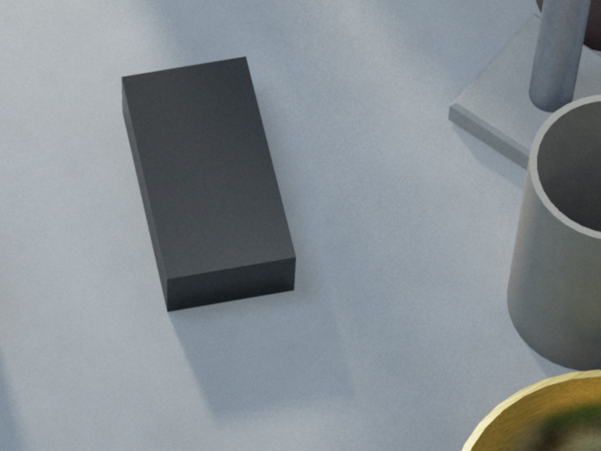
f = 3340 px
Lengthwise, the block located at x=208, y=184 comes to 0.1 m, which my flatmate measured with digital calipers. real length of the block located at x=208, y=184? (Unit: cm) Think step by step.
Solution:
True size ≈ 10.0 cm (from the question)
So the length is 10.0 cm.
